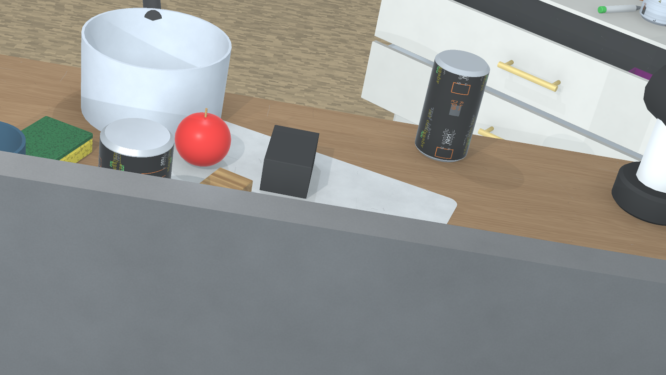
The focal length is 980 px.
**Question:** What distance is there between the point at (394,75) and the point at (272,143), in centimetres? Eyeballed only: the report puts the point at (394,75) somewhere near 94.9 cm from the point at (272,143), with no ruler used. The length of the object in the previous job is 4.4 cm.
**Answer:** 85.9 cm

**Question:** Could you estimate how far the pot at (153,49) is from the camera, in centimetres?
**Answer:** 122.2 cm

